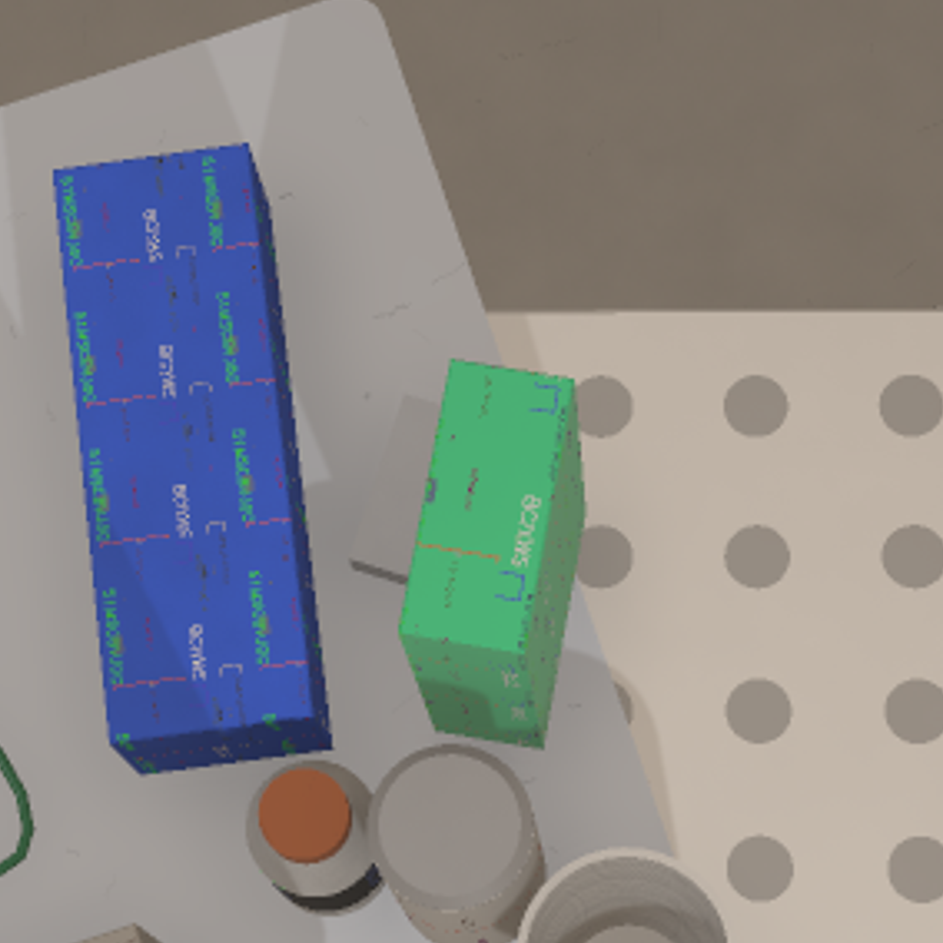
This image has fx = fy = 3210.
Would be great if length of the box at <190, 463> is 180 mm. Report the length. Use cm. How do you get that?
Distance from the camera ≈ 113.3 cm
Edge pixels: (152, 157), (223, 761)
Size in the image = √((223 − 152)² + (761 − 157)²) = 608 px
Real size = distance from the camera × size in the image ÷ focal length = 113.3 × 608 ÷ 3210 = 21.5 cm
